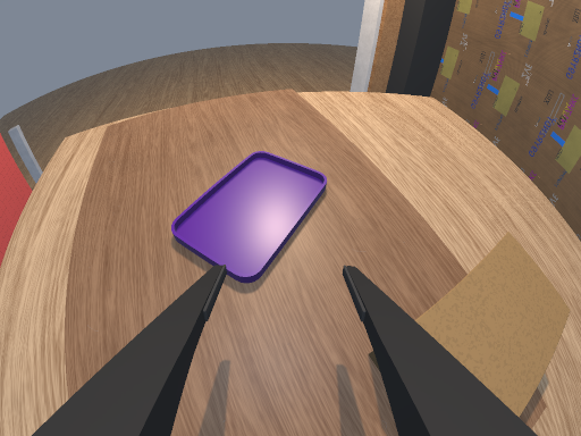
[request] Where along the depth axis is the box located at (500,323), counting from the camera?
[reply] 11.5 cm
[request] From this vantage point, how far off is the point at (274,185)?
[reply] 26.6 cm
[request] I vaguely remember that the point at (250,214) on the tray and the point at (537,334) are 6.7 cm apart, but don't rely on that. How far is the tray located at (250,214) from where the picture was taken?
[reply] 23.8 cm
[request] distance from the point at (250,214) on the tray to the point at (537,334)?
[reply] 26 cm
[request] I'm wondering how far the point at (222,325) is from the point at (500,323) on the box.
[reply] 19 cm
